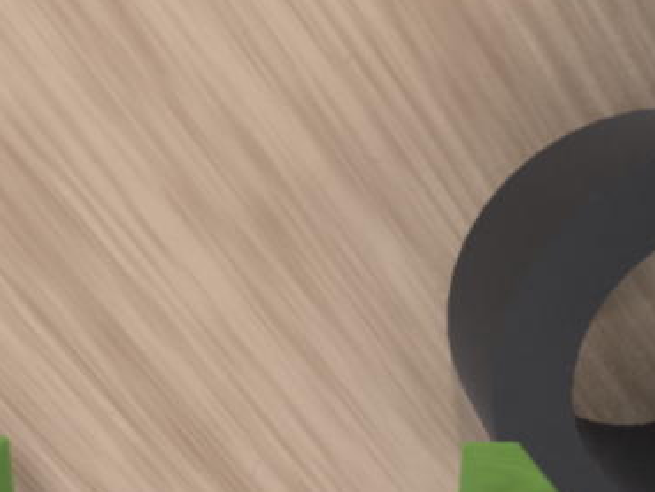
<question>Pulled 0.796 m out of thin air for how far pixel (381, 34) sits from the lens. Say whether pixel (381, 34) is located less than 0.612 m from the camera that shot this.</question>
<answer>Yes</answer>
